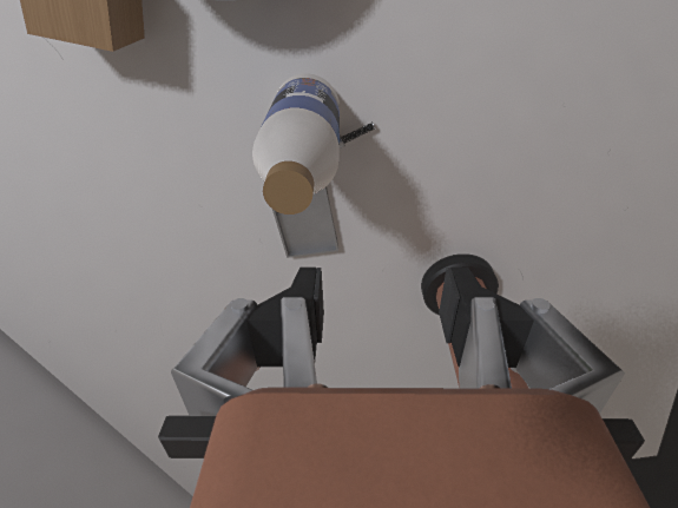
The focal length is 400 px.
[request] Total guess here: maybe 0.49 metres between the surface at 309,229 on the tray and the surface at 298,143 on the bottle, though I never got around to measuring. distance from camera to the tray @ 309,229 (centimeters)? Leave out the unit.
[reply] 45.2
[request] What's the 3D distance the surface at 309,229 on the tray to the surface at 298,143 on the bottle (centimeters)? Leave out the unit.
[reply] 20.2
